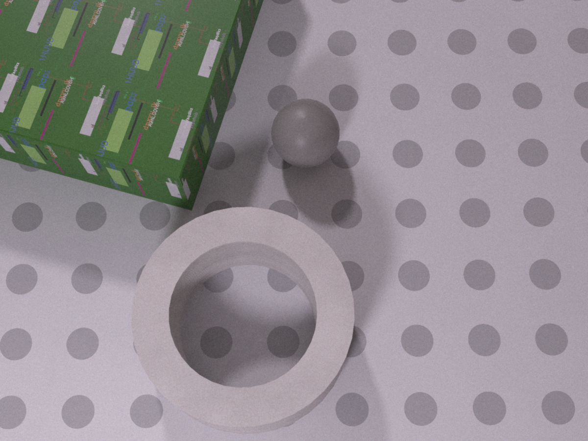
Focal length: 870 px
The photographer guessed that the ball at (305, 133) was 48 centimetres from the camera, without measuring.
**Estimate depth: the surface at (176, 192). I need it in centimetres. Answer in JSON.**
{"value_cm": 48.6}

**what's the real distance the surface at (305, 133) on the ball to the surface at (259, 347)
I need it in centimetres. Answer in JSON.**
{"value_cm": 12.3}

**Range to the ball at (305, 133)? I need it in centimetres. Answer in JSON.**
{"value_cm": 48.5}

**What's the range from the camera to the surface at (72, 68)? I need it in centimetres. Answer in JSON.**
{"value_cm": 48.1}

